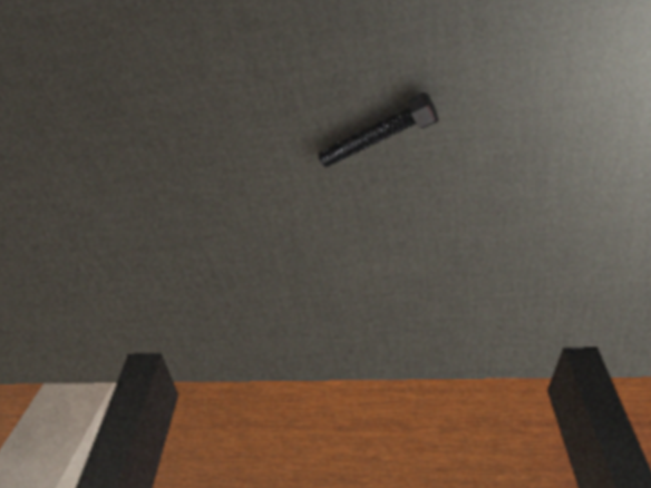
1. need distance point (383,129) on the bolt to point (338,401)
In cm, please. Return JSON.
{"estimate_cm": 181.3}
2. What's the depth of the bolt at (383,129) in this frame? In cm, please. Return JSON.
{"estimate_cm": 22.7}
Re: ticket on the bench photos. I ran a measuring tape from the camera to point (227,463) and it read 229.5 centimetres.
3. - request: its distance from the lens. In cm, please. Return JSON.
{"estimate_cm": 229.5}
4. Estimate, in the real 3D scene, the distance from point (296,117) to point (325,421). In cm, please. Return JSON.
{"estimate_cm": 188.8}
